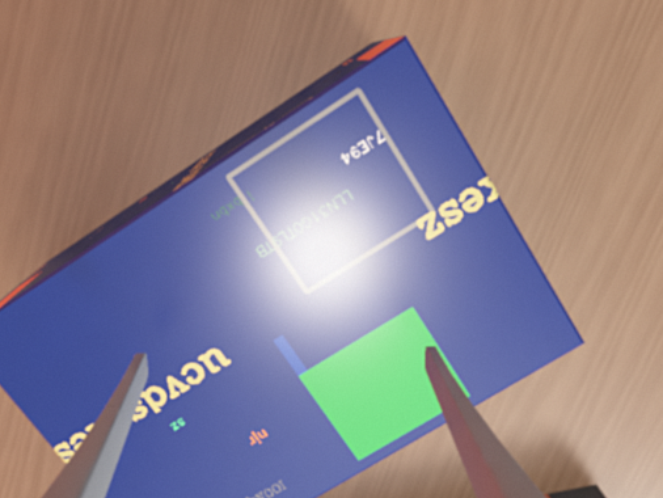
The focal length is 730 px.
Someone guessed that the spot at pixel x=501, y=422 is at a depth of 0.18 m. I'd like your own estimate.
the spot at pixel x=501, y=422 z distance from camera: 0.266 m
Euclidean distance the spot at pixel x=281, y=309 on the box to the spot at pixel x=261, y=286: 0.008 m
